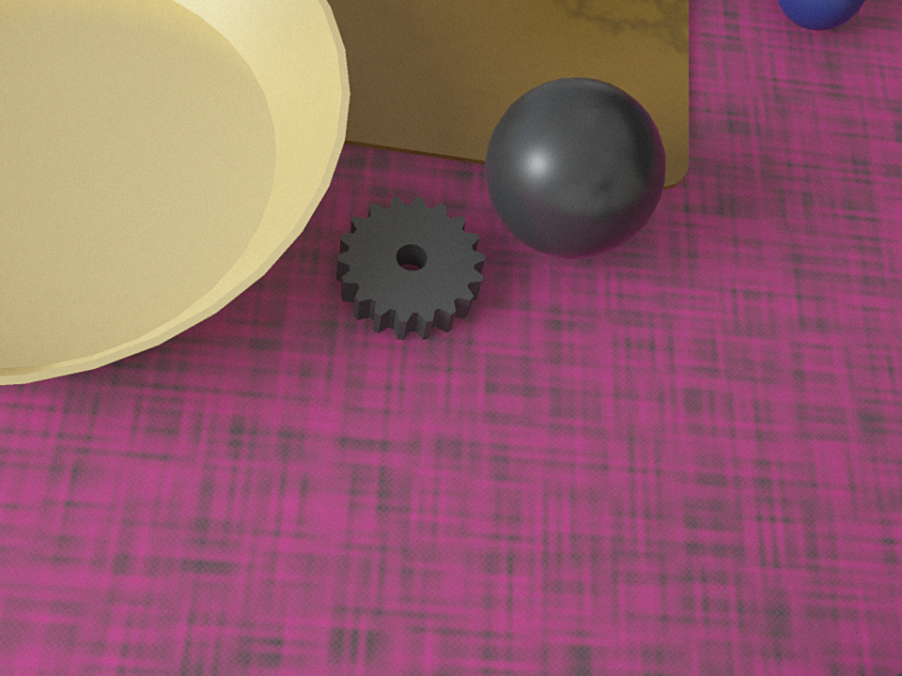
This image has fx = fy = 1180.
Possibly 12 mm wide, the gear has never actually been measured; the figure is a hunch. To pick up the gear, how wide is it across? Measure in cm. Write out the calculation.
Depth ≈ 44.1 cm
Edges: (336, 268), (482, 268)
Apparent size = 482 - 336 = 146 px
Real size = depth × apparent size / focal length = 44.1 × 146 / 1180 = 5.5 cm
